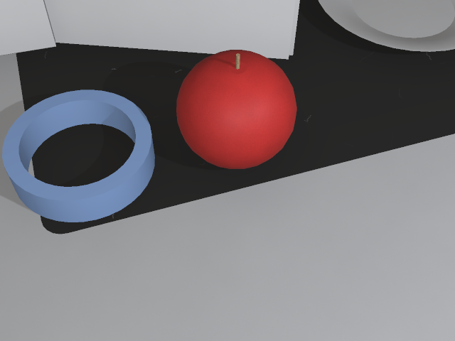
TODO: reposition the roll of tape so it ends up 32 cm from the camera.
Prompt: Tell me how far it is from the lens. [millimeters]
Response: 413

